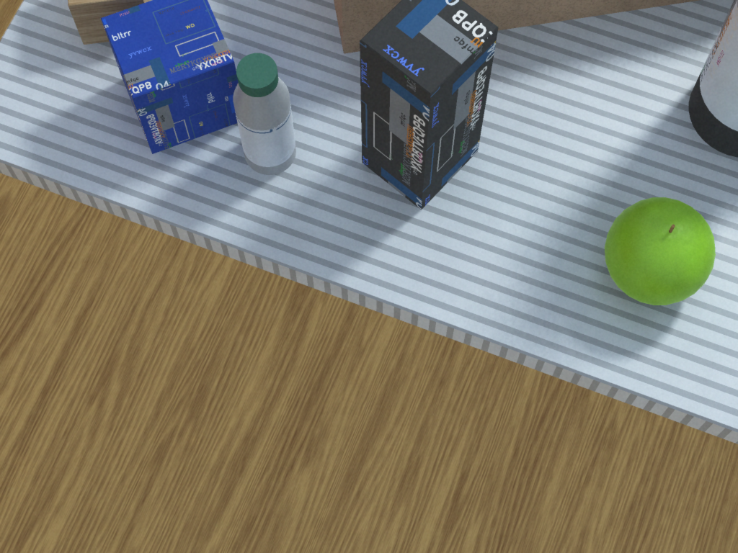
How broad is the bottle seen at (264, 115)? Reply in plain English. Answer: Approximately 0.042 m.
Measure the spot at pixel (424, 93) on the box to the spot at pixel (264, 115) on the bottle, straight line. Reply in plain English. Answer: My estimate is 0.149 m.
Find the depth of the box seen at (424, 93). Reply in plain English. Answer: 0.867 m, roughly.
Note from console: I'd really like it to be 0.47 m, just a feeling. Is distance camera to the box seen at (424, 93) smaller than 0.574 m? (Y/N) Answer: N
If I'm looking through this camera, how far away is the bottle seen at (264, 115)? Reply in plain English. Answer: Estimated at 0.96 m.
